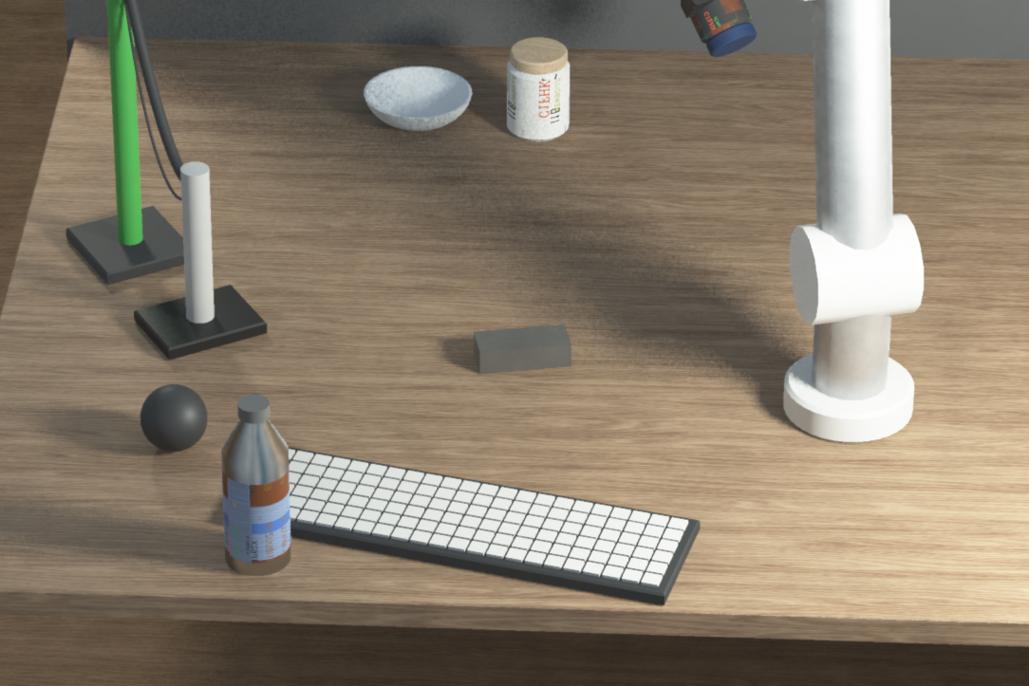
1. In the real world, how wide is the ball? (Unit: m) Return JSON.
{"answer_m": 0.07}
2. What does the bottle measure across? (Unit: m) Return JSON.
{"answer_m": 0.06}
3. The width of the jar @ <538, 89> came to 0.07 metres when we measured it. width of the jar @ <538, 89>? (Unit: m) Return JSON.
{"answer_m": 0.07}
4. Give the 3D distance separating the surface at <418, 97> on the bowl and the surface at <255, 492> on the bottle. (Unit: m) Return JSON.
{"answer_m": 0.96}
